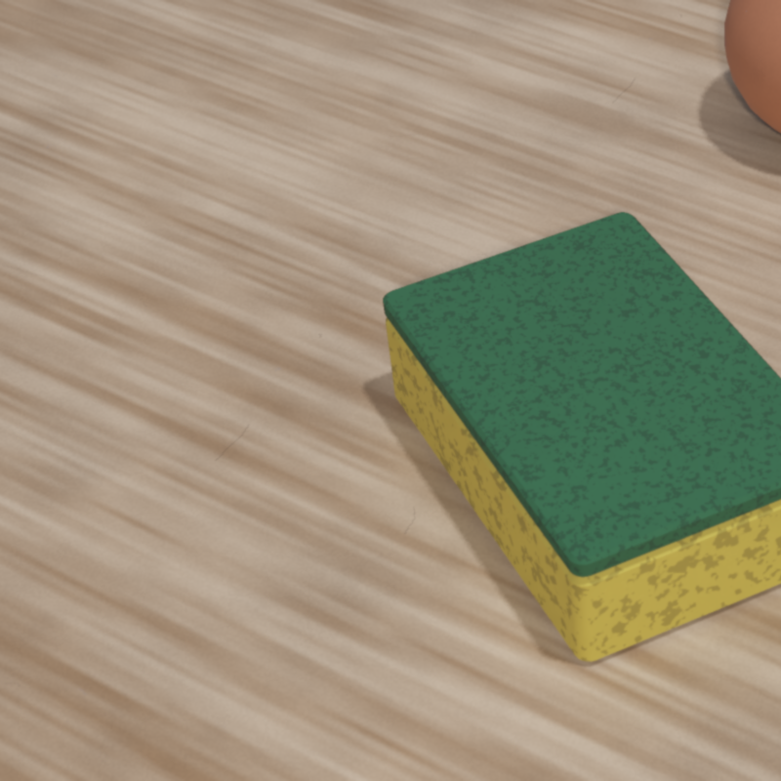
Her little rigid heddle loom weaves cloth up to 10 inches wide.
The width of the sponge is 3 inches.
